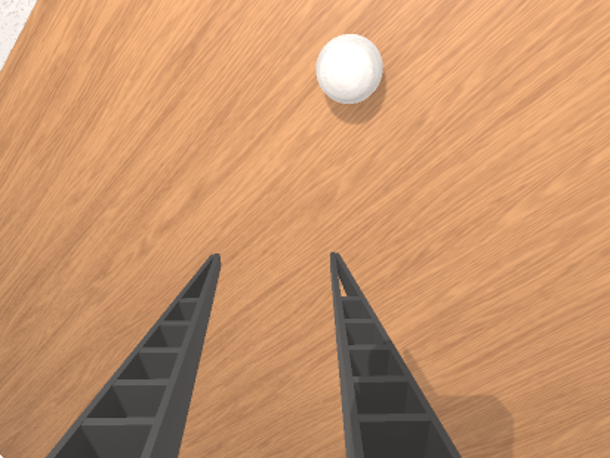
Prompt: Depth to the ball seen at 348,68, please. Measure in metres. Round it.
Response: 0.34 m

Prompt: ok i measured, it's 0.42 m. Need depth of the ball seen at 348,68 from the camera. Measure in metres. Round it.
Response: 0.42 m

